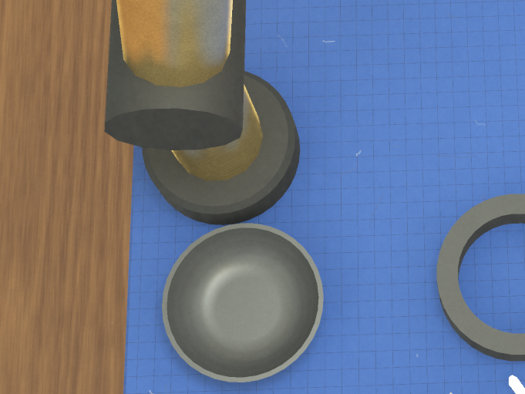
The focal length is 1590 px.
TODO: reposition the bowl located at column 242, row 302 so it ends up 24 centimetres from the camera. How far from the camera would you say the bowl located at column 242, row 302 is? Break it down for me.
Real size ≈ 9.9 cm
Edge pixels: (184, 360), (300, 245)
Size in pixels = sqrt((300 - 184)^2 + (360 - 245)^2) = 163 px
Depth = focal length * real size / size in pixels = 1590 * 9.9 / 163 = 96.6 cm
